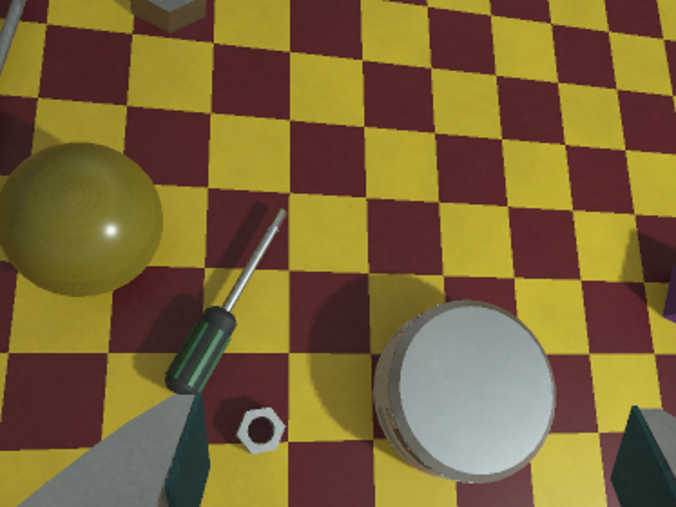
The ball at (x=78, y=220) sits 10.5 inches from the camera.
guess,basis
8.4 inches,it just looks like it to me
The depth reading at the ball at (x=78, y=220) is 10.5 inches.
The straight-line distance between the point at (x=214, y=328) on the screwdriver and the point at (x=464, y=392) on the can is 4.7 inches.
